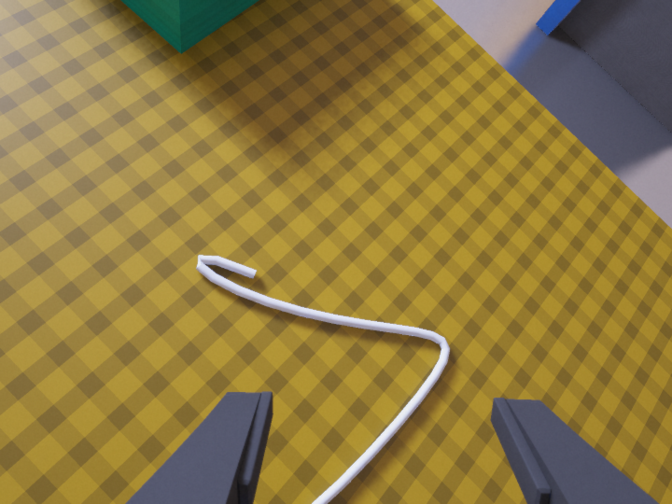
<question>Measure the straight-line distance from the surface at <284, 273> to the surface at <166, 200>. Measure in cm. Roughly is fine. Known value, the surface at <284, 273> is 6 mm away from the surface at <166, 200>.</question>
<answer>About 6 cm, going by the photo. Is 6 mm a typo?</answer>
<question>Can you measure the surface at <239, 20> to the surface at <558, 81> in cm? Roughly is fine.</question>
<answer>132 cm</answer>
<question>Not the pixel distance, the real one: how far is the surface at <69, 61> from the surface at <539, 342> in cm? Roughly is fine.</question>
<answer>27 cm</answer>
